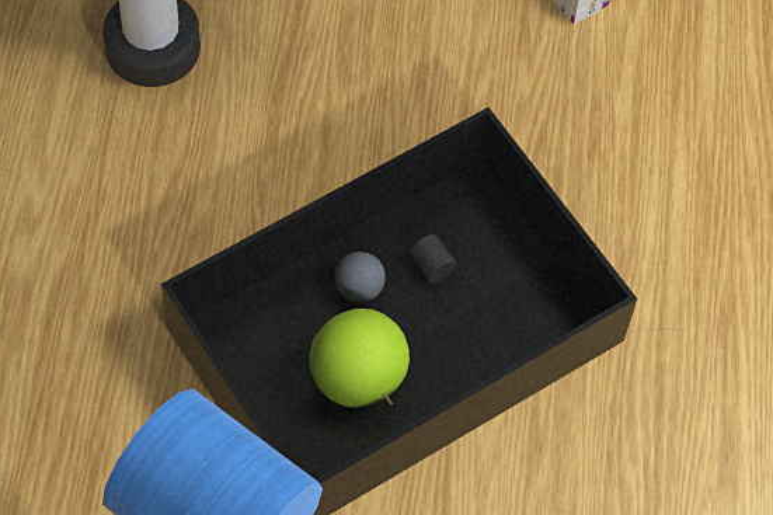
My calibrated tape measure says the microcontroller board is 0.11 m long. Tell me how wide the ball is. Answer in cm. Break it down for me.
Depth ≈ 162.7 cm
Endpoints: (335, 276), (385, 276)
Apparent span = 385 − 335 = 50 px
Focal length ≈ 2080 px
Actual span = depth × apparent span ÷ focal length = 162.7 × 50 ÷ 2080 = 3.9 cm
